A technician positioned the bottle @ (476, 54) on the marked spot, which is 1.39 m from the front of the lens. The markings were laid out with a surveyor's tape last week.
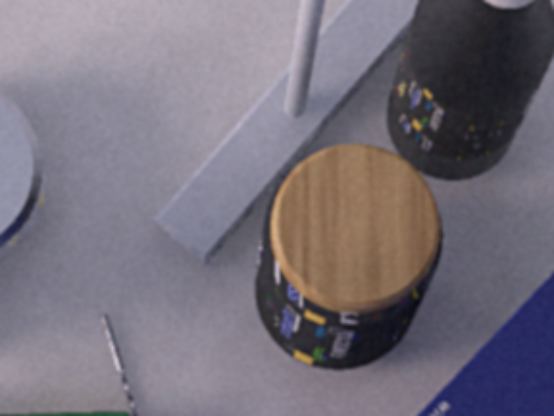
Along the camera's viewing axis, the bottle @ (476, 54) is 1.39 m out.
